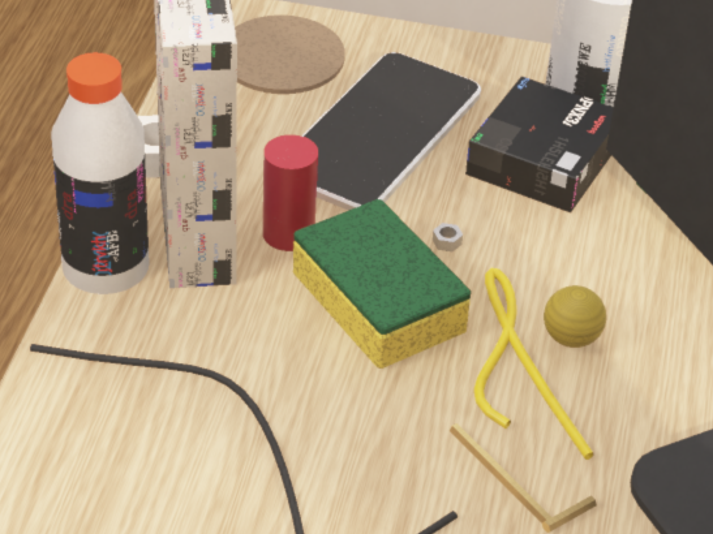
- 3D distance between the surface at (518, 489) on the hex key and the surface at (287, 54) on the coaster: 410 mm
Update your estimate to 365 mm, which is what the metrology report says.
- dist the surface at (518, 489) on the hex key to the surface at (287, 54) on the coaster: 365 mm
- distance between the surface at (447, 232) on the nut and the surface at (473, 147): 57 mm
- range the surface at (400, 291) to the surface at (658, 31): 183 mm
